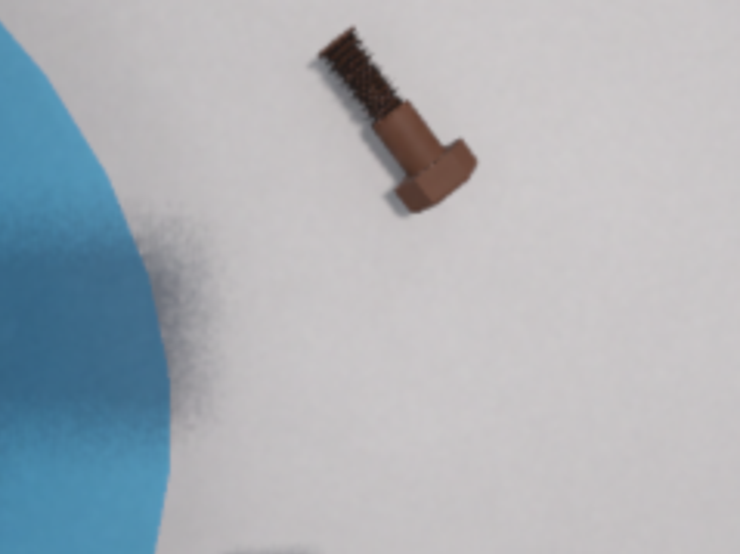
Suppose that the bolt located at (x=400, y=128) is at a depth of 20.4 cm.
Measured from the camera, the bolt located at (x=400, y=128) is 20.4 cm away.
